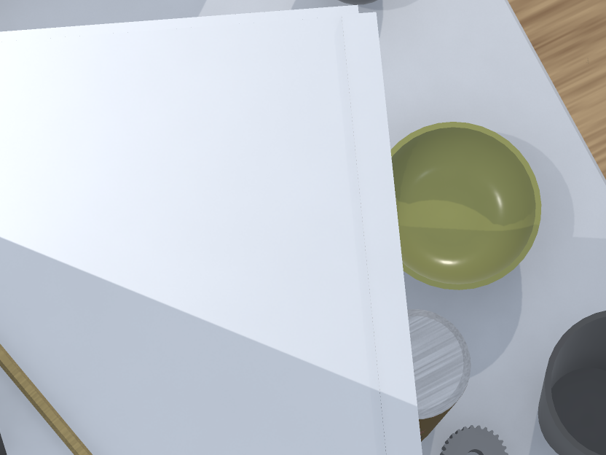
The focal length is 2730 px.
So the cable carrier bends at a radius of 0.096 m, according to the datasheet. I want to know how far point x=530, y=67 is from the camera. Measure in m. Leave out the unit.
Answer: 1.47
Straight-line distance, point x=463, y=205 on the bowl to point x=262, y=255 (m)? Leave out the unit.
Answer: 0.433
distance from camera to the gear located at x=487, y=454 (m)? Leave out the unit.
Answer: 1.414
